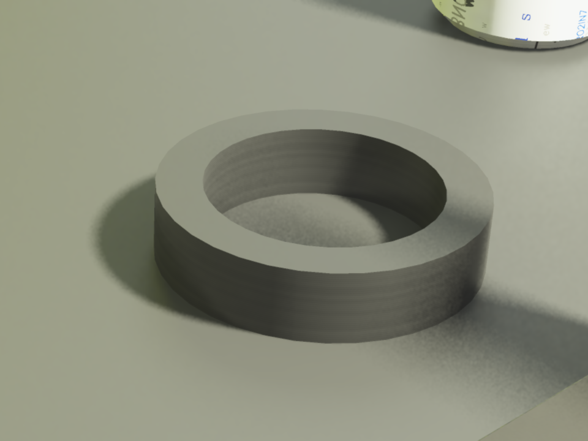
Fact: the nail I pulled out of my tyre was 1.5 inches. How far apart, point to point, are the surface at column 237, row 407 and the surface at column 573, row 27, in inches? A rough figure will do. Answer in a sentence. Between the surface at column 237, row 407 and the surface at column 573, row 27, the distance is 11 inches.
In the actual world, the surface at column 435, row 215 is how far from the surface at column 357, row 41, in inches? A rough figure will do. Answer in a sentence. Measured in 3D, the distance from the surface at column 435, row 215 to the surface at column 357, row 41 is 6 inches.
